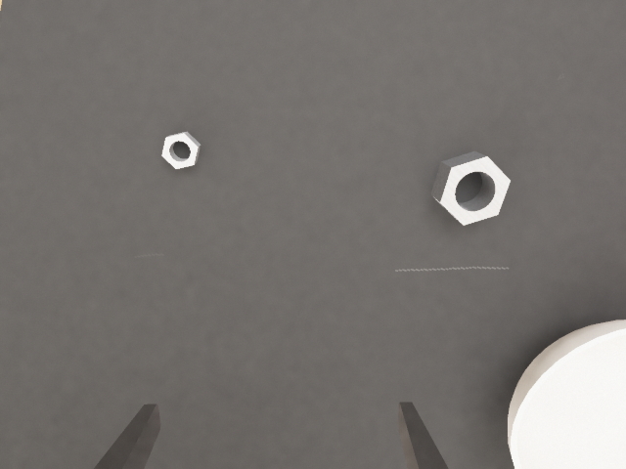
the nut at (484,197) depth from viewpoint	19.7 cm
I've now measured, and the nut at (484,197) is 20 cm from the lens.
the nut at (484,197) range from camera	20 cm
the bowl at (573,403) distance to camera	24.4 cm
